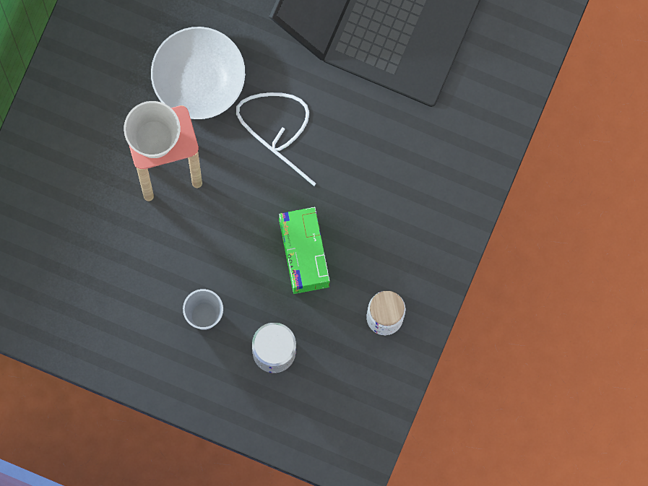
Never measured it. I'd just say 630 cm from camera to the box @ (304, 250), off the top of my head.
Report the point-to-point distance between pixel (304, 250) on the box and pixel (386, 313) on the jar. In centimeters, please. 18 cm
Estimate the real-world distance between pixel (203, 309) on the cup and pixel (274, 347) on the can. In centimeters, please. 18 cm
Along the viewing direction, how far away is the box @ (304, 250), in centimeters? 548 cm
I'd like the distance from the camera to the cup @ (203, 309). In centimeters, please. 554 cm
